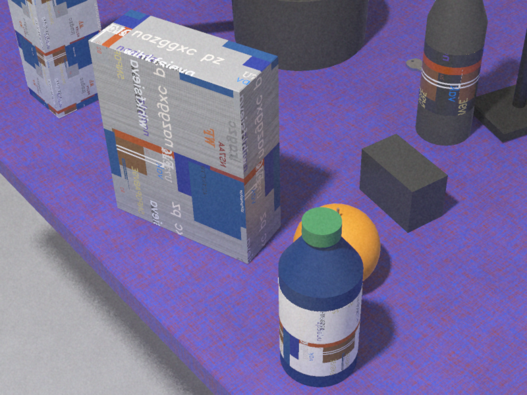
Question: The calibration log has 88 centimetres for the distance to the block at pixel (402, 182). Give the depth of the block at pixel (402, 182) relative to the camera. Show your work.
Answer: Depth = 88.0 cm (as stated)
No estimate is needed, so the answer is 88.0 cm.
